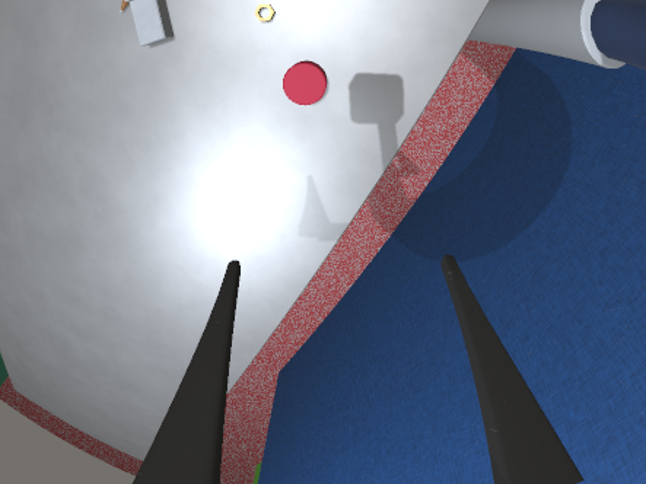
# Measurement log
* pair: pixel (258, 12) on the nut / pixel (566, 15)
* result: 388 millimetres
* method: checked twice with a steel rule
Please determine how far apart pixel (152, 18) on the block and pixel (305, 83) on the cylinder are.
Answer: 197 millimetres
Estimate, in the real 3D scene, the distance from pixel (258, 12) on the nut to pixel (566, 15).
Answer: I get 388 millimetres.
